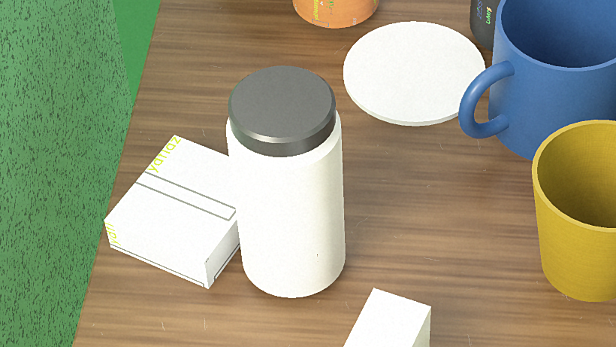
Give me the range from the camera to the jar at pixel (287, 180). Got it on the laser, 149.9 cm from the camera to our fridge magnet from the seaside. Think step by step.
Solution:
Physical size ~ 6.0 cm
Edges: (233, 185), (342, 178)
Apparent size = sqrt((342 - 233)**2 + (185 - 178)**2) = 109 px
Focal length ~ 1410 px
Distance = focal length * physical size / apparent size = 1410 * 6.0 / 109 = 77.6 cm
